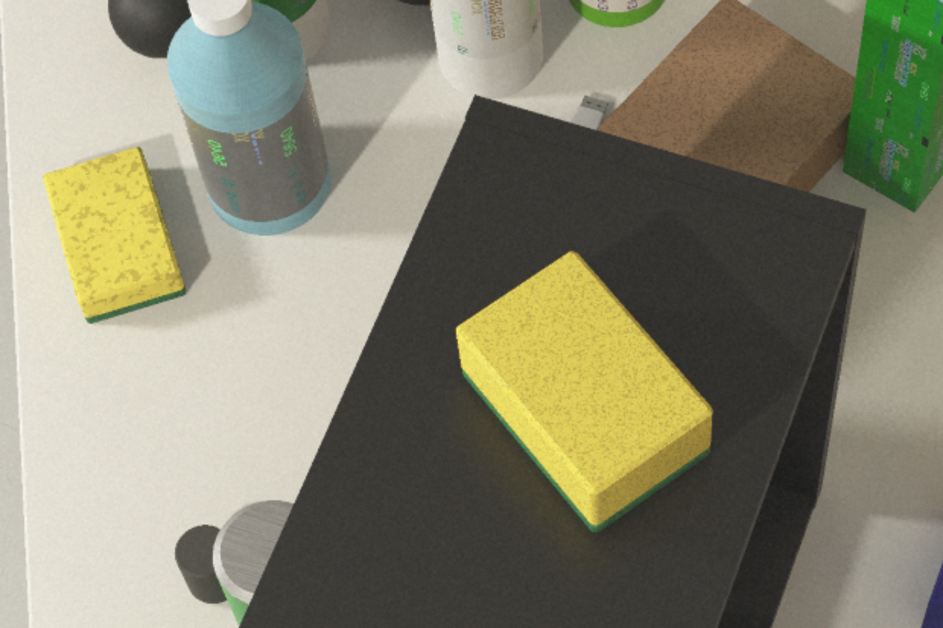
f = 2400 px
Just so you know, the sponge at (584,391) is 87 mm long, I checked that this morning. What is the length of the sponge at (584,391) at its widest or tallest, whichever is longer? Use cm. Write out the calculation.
Physical size = 8.7 cm, as given
Answer: 8.7 cm
